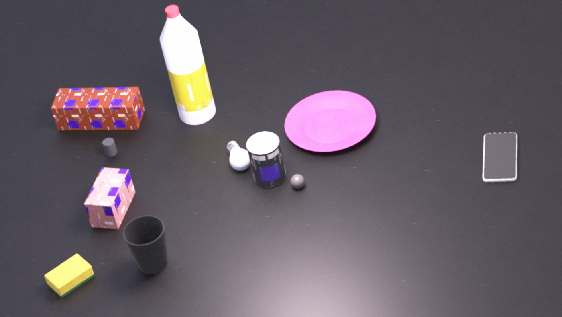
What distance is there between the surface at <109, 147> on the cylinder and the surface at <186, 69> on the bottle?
Straight-line distance, the surface at <109, 147> on the cylinder to the surface at <186, 69> on the bottle: 26 cm.
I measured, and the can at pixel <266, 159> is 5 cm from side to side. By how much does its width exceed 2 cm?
Going by the figure you gave, it's 3 cm.
